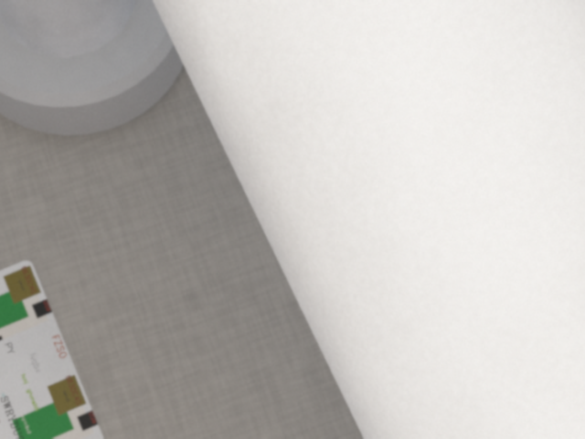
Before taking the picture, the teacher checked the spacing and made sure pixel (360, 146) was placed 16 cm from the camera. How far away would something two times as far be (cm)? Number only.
32
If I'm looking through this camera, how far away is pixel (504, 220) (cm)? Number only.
15.6
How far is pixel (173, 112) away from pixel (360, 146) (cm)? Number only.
44.6
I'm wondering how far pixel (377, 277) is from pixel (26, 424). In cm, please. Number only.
40.9
